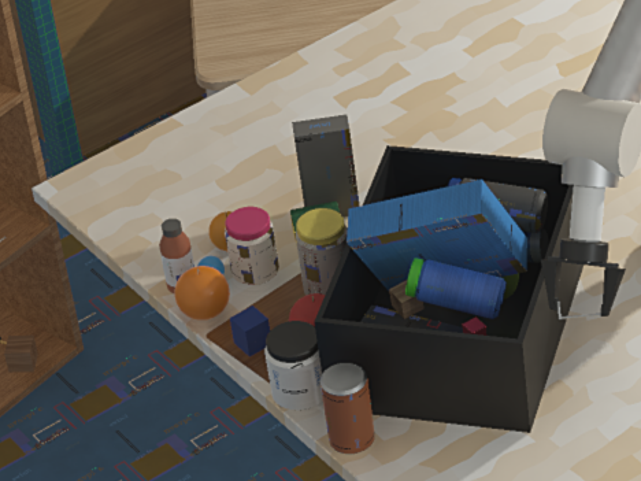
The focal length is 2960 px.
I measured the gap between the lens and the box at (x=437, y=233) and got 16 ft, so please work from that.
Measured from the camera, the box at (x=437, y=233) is 16 ft away.
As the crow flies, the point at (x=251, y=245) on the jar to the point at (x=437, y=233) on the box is 1.3 ft.
